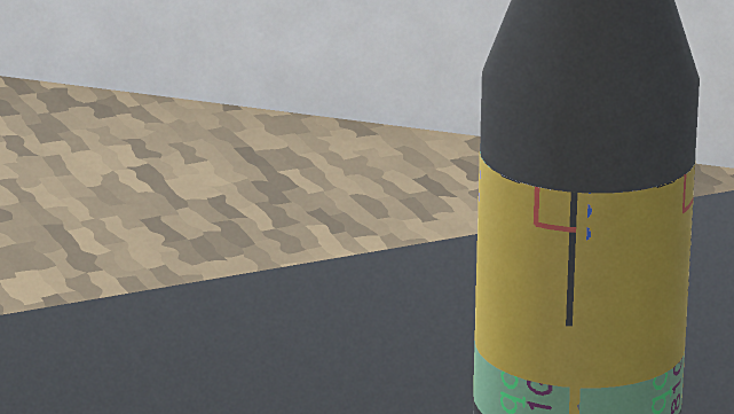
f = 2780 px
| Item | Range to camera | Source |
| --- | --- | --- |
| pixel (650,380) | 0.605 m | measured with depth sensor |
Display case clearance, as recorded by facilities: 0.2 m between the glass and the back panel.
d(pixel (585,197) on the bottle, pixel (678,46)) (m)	0.038
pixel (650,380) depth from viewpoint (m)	0.605
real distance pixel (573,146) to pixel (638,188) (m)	0.017
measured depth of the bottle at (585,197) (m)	0.584
